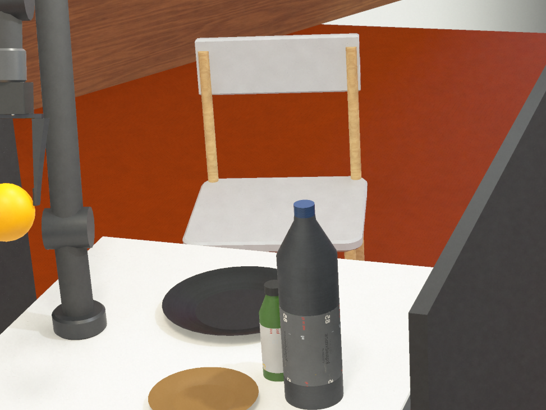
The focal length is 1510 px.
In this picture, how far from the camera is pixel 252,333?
240 cm
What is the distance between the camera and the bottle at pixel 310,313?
215 cm
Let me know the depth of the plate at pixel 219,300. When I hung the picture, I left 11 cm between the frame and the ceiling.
255 cm
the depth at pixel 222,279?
261 cm
